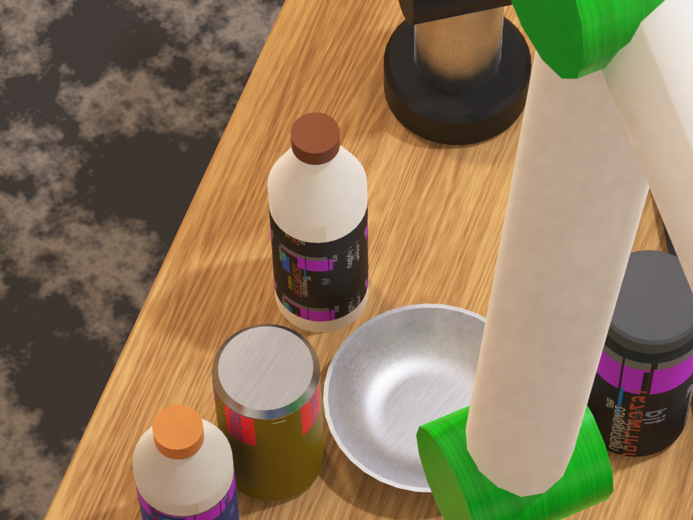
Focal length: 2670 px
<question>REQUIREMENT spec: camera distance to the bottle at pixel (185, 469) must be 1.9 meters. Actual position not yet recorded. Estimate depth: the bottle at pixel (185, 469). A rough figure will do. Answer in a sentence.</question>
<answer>The bottle at pixel (185, 469) is at a depth of 1.6 meters.</answer>
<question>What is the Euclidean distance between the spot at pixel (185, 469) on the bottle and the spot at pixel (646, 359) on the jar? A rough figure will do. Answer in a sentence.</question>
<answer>The 3D distance between the spot at pixel (185, 469) on the bottle and the spot at pixel (646, 359) on the jar comes to 0.3 meters.</answer>
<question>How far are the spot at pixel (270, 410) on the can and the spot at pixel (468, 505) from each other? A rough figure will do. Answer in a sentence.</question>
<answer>The straight-line distance between the spot at pixel (270, 410) on the can and the spot at pixel (468, 505) is 0.2 meters.</answer>
